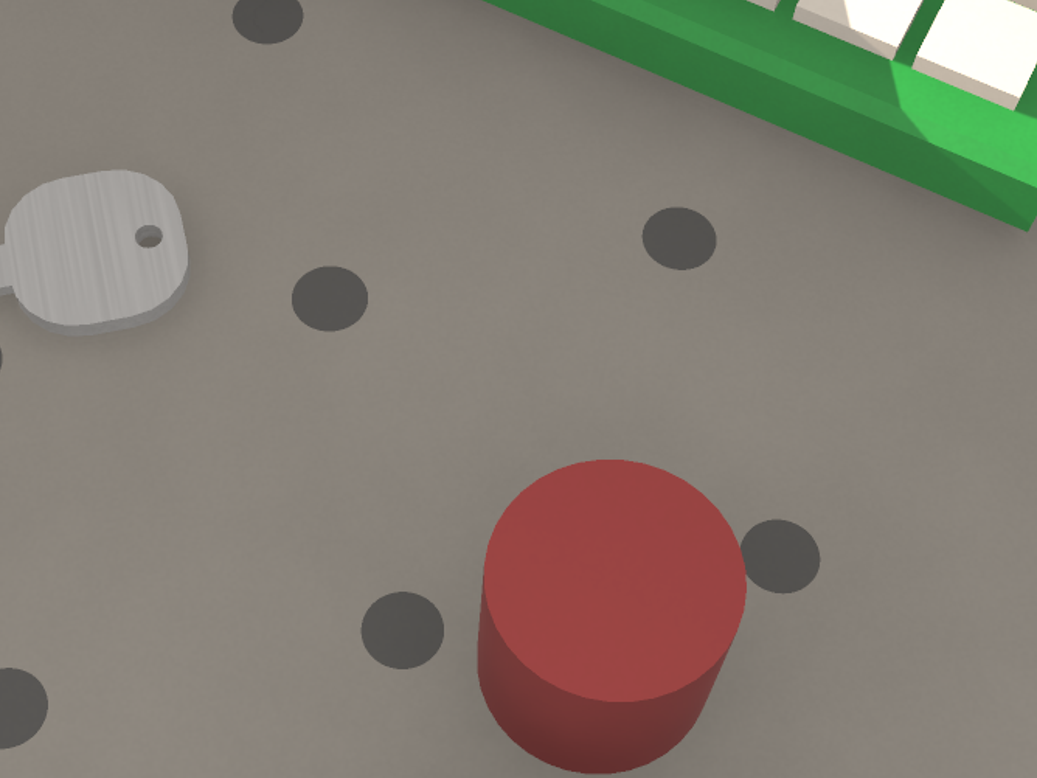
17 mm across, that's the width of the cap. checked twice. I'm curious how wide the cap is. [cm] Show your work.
Real size = 1.7 cm, as given
No estimate is needed, so the answer is 1.7 cm.
